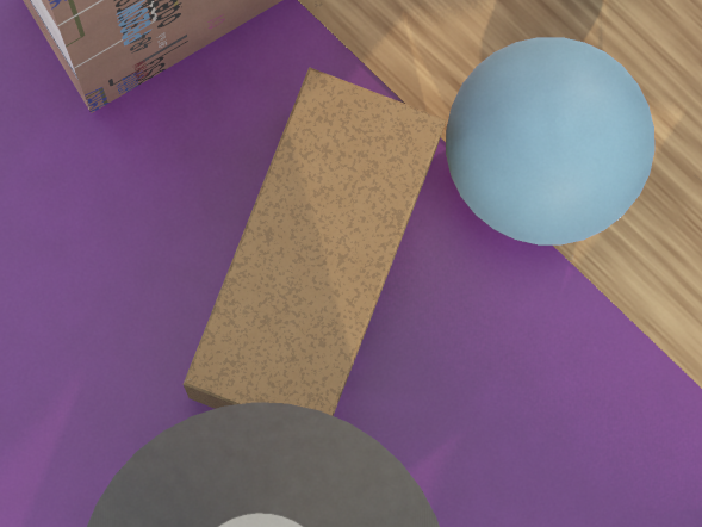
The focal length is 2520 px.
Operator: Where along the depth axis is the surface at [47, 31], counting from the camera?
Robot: approximately 80.1 cm
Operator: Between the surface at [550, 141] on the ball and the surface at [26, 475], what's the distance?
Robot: approximately 20.4 cm
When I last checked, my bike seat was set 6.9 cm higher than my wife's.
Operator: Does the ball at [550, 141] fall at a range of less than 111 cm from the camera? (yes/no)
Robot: yes
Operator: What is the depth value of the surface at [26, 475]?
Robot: approximately 82.3 cm
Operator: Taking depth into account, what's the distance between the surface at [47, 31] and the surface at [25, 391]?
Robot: approximately 11.9 cm
